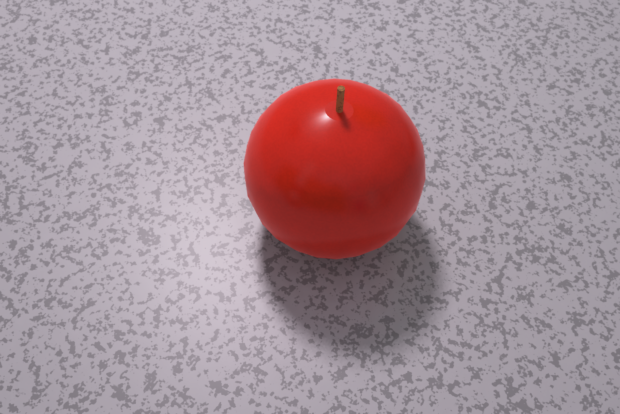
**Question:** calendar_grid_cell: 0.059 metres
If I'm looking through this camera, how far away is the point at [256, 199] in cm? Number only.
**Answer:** 23.9

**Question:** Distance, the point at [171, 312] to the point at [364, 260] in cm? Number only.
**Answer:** 7.7

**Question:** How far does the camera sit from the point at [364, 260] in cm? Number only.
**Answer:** 26.8

